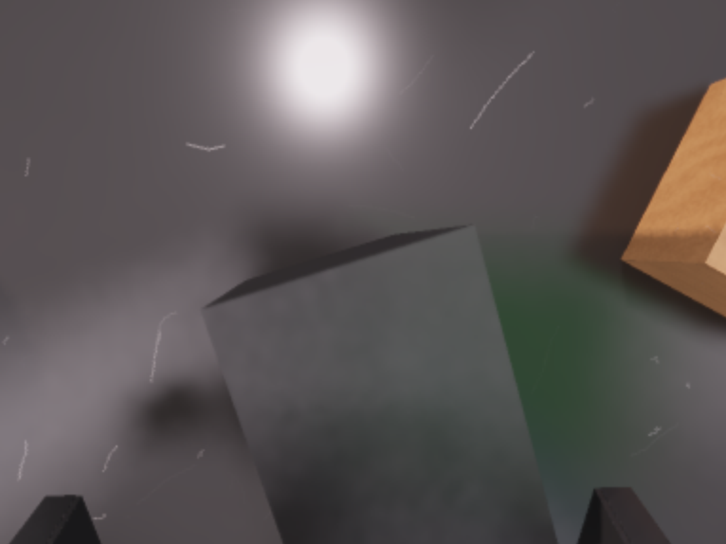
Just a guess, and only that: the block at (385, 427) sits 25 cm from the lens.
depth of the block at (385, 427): 8.1 cm
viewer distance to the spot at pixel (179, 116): 13.7 cm
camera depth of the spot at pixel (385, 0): 14.3 cm
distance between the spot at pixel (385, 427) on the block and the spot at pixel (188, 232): 8.8 cm
